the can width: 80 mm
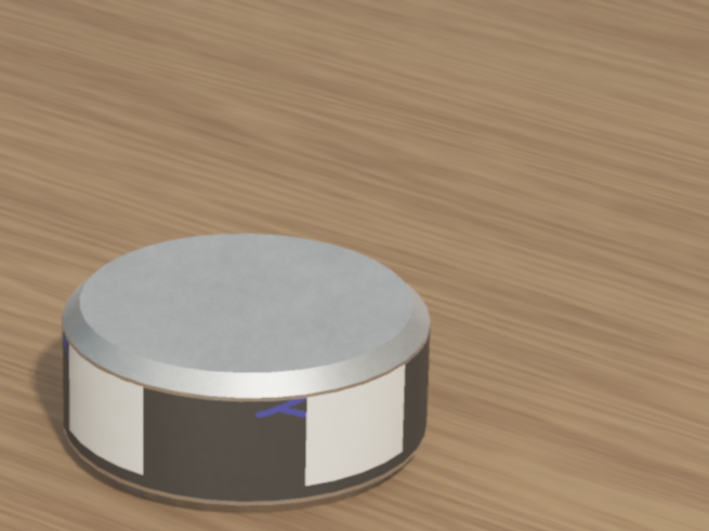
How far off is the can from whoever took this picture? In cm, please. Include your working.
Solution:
Real size = 8.0 cm (as stated)
Endpoints: (63, 373), (428, 373)
Size in pixels = 428 − 63 = 365 px
Focal length ≈ 3870 px
Distance = focal length × real size ÷ size in pixels = 3870 × 8.0 ÷ 365 = 84.8 cm
